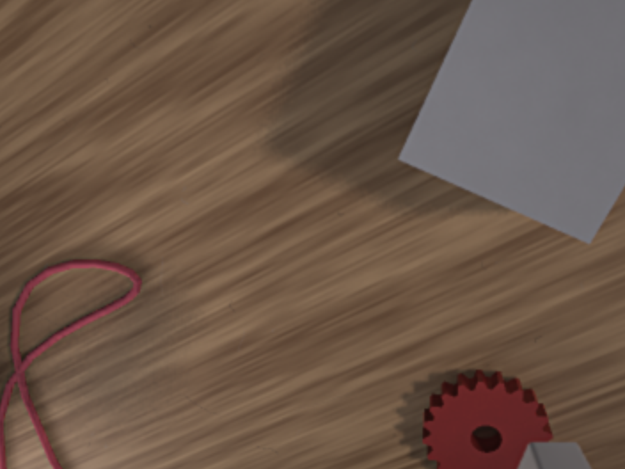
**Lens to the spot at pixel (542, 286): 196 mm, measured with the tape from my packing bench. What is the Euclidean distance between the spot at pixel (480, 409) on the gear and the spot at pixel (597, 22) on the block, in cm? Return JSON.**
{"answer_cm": 11.1}

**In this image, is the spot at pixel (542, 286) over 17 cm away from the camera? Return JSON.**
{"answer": true}

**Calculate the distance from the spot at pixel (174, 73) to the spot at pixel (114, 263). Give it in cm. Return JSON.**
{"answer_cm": 6.5}

